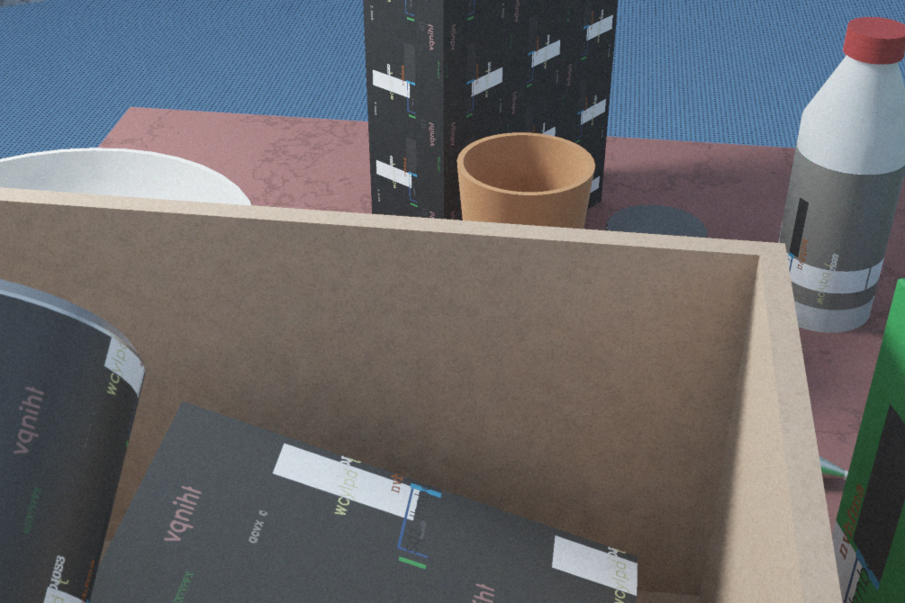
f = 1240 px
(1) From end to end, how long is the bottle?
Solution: Somewhere around 6.6 inches.
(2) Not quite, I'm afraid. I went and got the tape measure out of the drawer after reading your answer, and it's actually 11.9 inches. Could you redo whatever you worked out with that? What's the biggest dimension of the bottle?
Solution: 11.9 inches.
